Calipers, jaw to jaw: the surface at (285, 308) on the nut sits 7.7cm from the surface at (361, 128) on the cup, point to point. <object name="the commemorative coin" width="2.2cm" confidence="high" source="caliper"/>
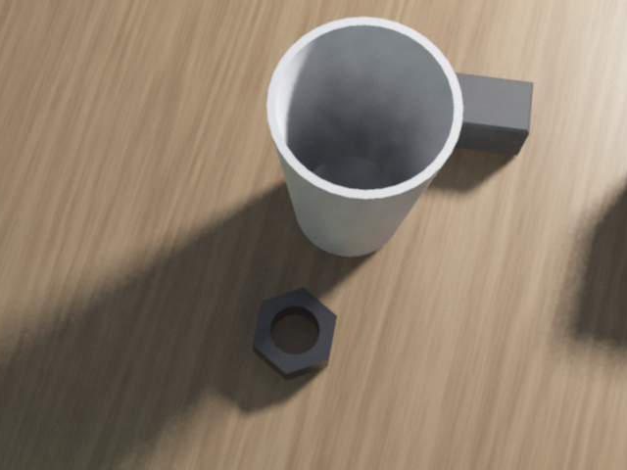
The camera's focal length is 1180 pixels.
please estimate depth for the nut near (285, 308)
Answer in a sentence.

The distance from the camera to the nut near (285, 308) is 46cm.

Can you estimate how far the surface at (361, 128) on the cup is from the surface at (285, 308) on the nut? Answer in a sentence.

Measured in 3D, the distance from the surface at (285, 308) on the nut to the surface at (361, 128) on the cup is 7.7cm.

